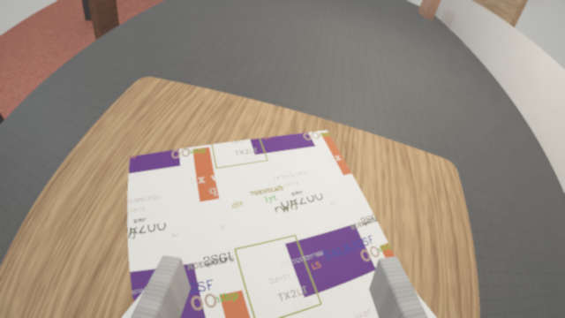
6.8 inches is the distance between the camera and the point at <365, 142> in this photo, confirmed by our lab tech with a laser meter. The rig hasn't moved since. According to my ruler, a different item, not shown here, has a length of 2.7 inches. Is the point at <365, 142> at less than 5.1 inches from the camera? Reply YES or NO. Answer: NO
